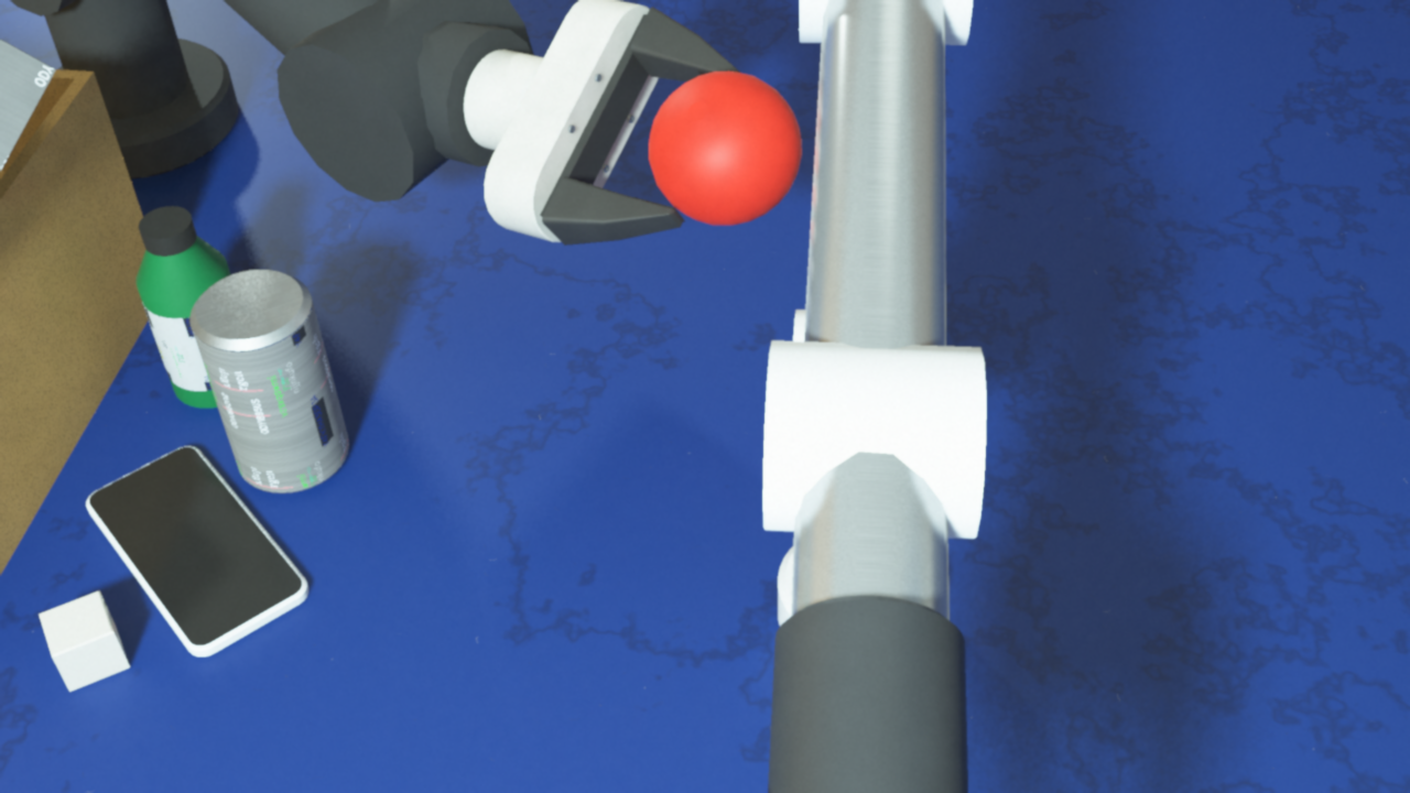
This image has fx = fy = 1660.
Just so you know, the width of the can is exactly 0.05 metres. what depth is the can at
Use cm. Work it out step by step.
True size ≈ 5.0 cm (as stated)
Edges: (216, 399), (327, 362)
Size in pixels = sqrt((327 - 216)^2 + (399 - 362)^2) = 117 px
Depth = focal length * true size / size in pixels = 1660 * 5.0 / 117 = 70.9 cm
